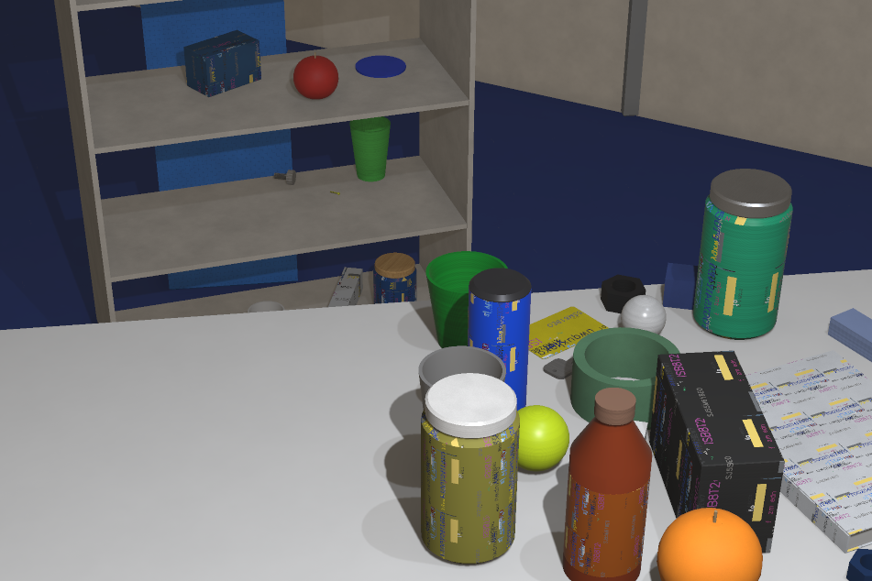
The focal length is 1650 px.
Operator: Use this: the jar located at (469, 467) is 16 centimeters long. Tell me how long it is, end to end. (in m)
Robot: 0.16 metres.
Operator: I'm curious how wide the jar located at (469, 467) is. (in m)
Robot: 0.08 metres.
